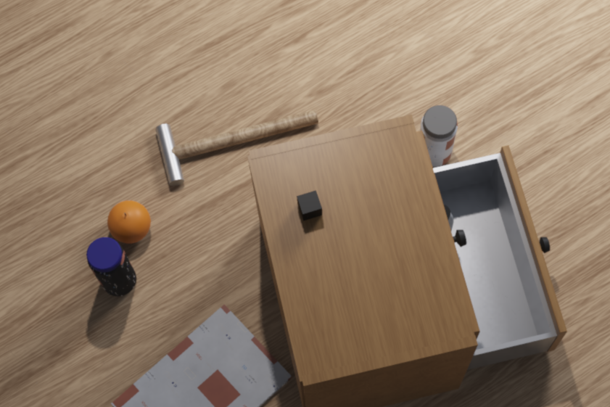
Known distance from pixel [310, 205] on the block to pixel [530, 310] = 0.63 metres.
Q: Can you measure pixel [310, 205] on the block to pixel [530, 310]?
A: 0.63 metres
